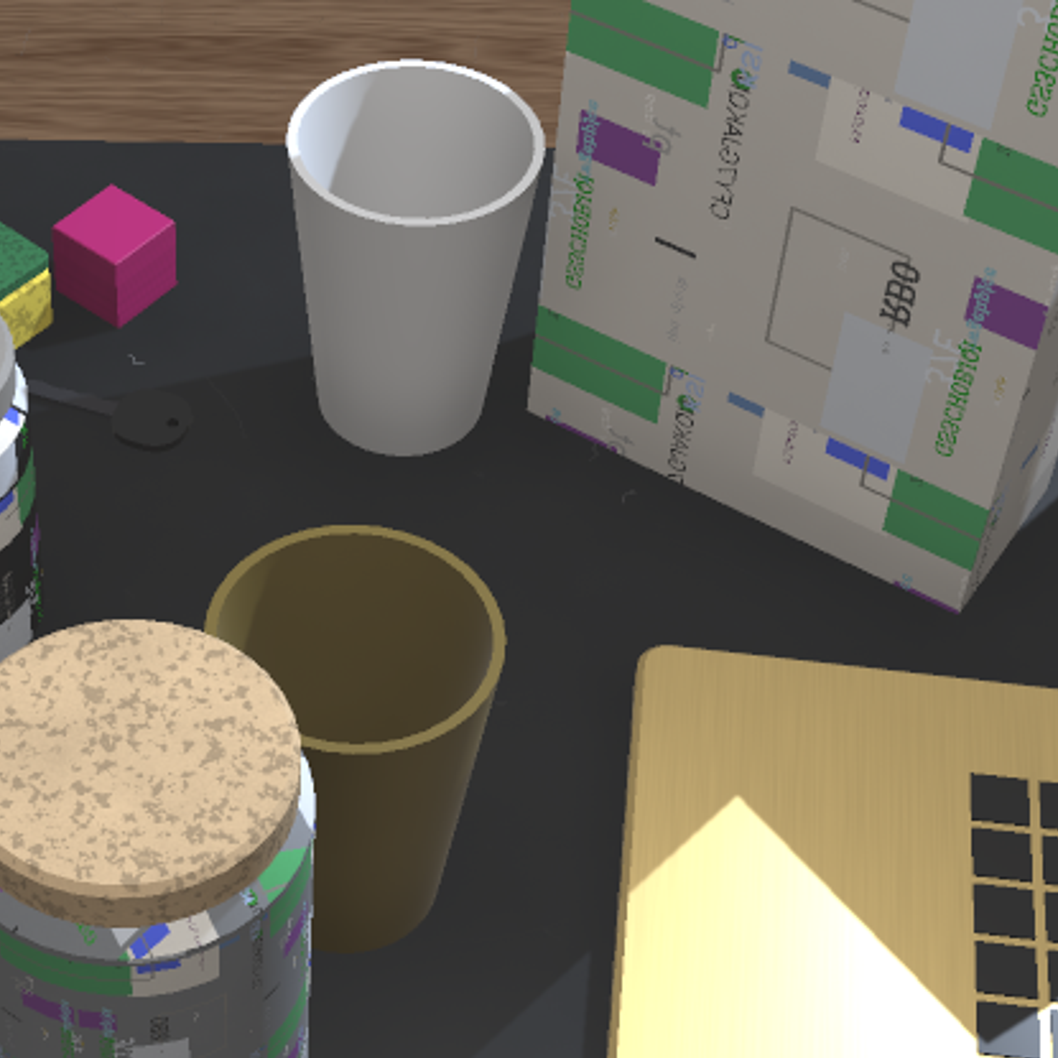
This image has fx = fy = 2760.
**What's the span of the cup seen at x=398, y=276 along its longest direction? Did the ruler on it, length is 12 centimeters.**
12 centimeters.

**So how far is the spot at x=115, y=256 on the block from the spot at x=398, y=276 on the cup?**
12.3 centimeters.

